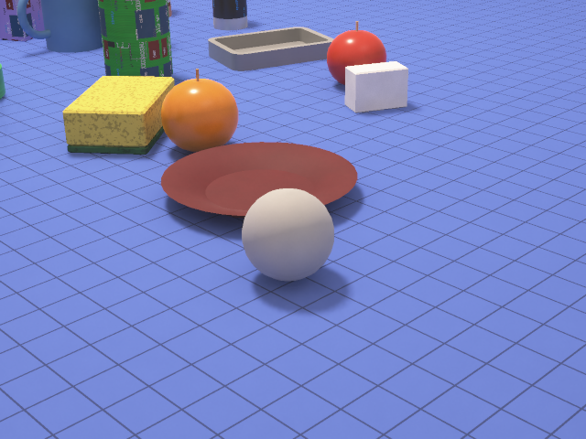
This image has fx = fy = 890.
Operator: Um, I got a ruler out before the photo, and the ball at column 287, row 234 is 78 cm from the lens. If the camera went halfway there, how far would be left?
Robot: That comes to 39 cm.
